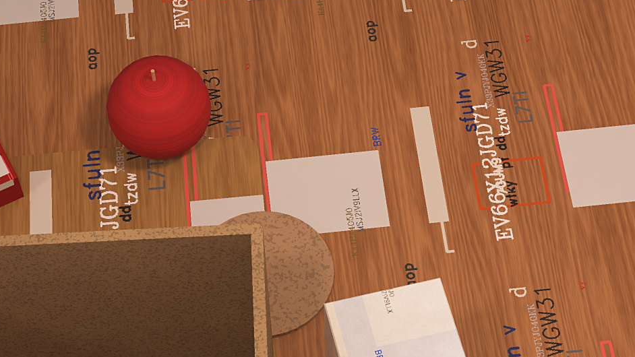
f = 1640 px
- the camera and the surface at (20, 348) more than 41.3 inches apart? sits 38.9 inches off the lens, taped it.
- nope
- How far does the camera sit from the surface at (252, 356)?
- roughly 39.9 inches
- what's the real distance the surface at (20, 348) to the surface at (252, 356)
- roughly 5.6 inches
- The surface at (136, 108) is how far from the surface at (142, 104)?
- roughly 0.2 inches
